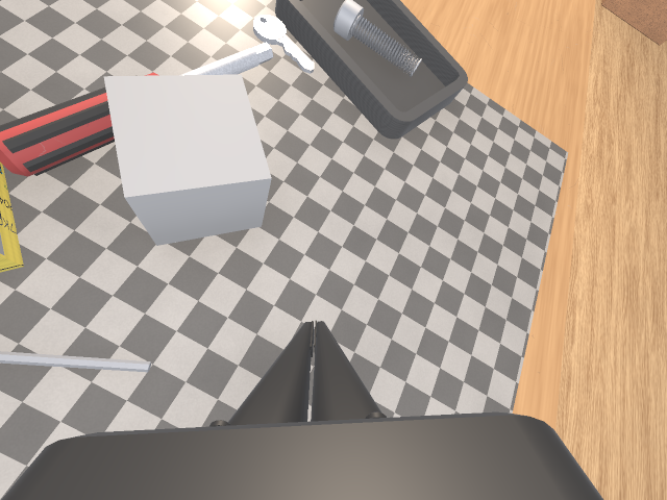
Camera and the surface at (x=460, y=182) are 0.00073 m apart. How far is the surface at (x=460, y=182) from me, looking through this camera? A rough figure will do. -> 0.00073 m can't be right. It looks like about 0.2 m.
